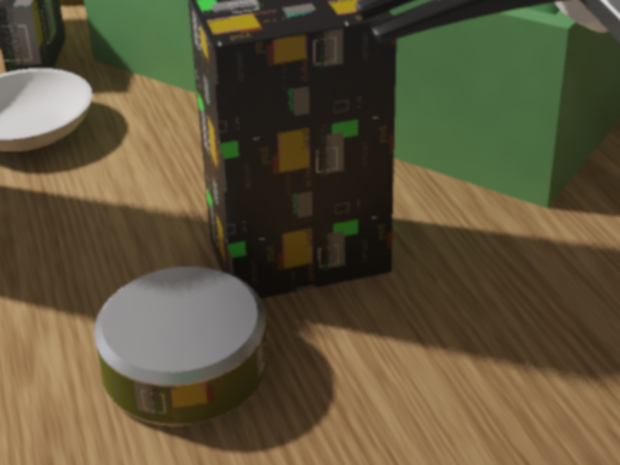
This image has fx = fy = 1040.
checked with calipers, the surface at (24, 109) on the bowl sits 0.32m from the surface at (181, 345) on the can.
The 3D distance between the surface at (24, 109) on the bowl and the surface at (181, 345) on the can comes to 0.32m.
